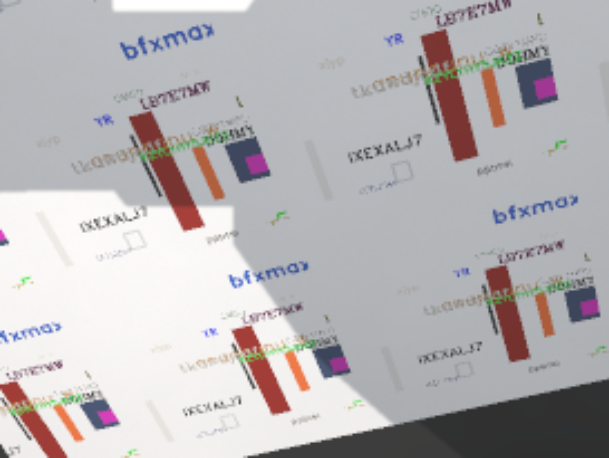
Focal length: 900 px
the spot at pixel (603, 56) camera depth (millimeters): 159
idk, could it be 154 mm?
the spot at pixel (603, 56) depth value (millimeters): 159
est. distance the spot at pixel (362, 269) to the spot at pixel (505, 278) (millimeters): 30
